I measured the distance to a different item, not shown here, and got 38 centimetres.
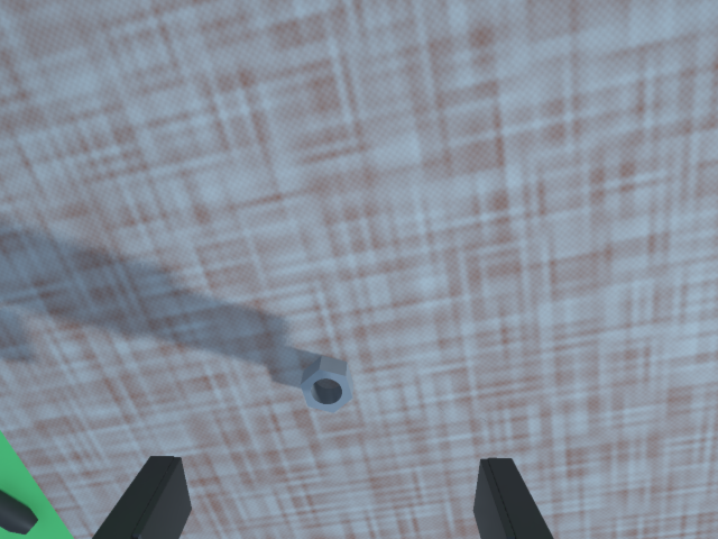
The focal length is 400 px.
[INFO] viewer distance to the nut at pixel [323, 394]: 17 centimetres
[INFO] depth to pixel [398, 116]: 14 centimetres
